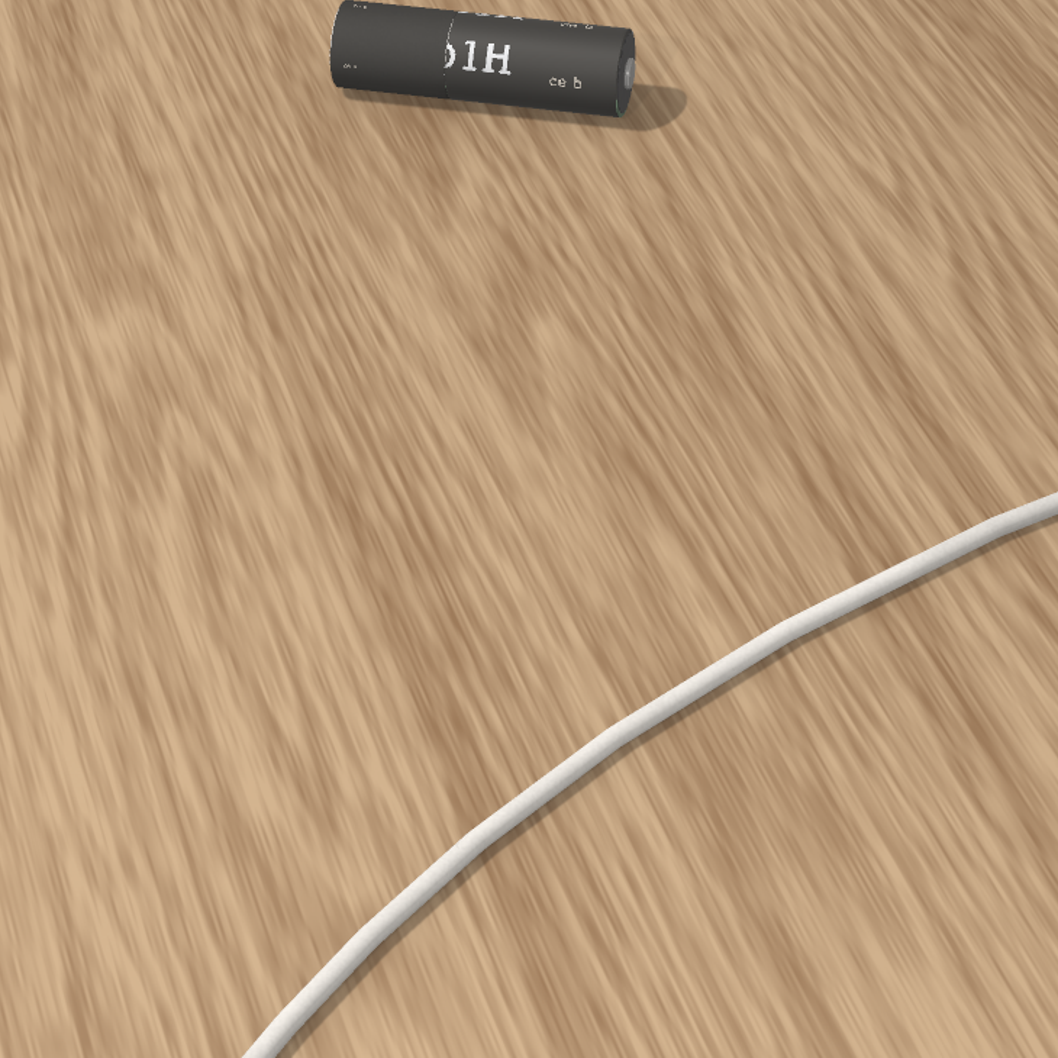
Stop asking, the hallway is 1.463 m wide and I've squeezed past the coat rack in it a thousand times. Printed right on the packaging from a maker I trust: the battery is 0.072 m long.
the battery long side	0.072 m
